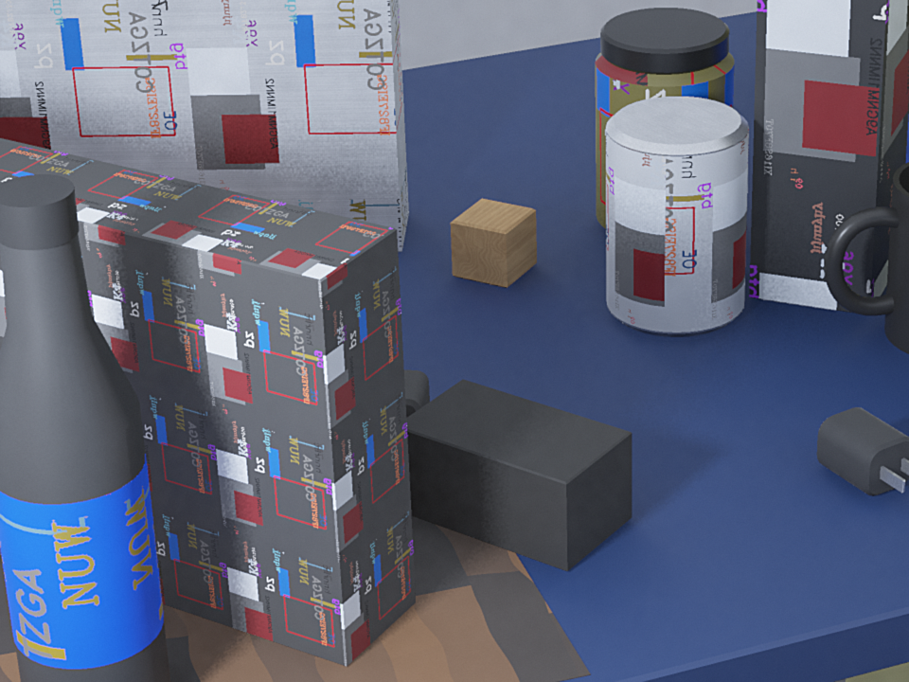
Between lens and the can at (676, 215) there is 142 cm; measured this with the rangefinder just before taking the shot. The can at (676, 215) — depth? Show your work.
Distance ≈ 142.0 cm, as given
Answer: 142.0 cm
